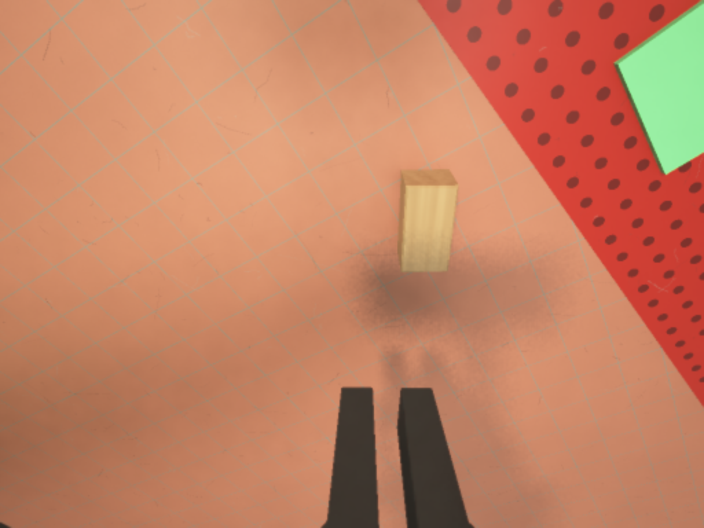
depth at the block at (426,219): 157 mm
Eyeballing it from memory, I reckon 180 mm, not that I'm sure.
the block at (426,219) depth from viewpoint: 157 mm
